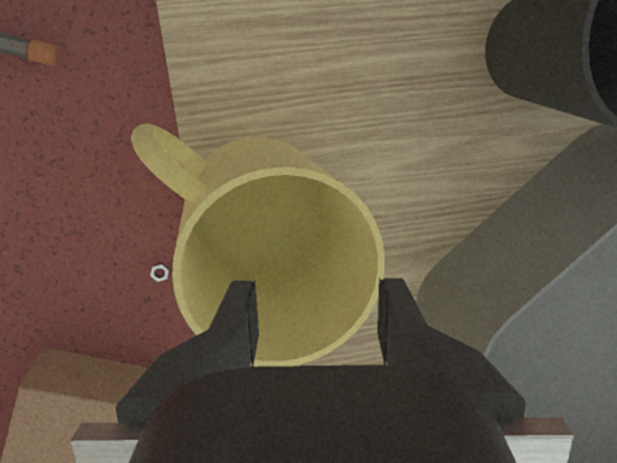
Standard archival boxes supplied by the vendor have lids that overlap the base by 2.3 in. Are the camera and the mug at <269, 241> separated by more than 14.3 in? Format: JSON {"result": false}
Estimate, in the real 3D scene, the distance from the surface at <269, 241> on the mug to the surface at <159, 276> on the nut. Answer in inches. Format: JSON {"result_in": 2.8}
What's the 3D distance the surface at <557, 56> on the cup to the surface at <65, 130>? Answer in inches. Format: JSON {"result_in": 9.9}
